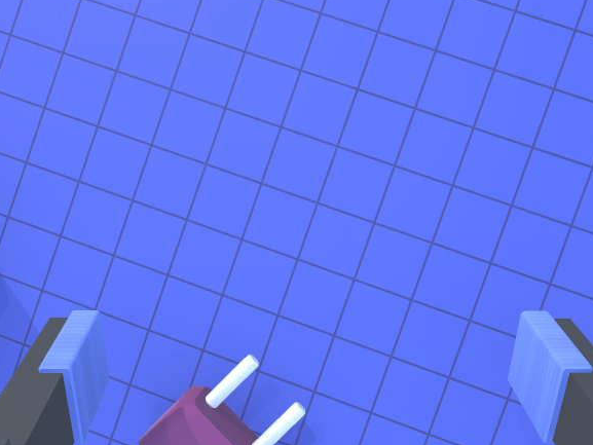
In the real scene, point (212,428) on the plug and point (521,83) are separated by 133 millimetres, point to point.
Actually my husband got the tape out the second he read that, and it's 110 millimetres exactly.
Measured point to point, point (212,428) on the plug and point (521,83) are 110 millimetres apart.
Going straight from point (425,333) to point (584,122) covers 64 millimetres.
